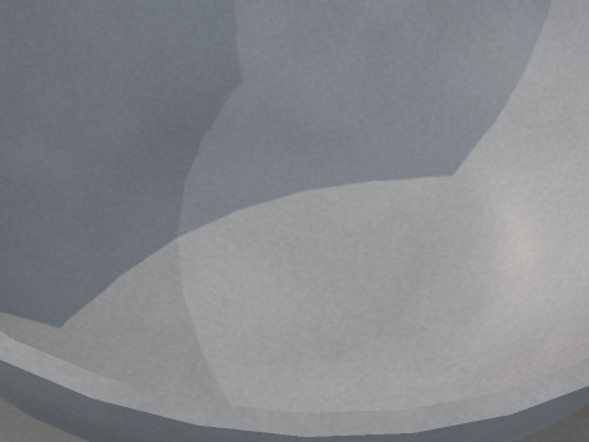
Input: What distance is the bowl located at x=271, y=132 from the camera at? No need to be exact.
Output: 24 centimeters.
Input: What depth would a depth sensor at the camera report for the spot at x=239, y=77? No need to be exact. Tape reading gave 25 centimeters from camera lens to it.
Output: 25 centimeters.
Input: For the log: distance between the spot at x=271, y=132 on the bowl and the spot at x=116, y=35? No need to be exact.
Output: 3 centimeters.
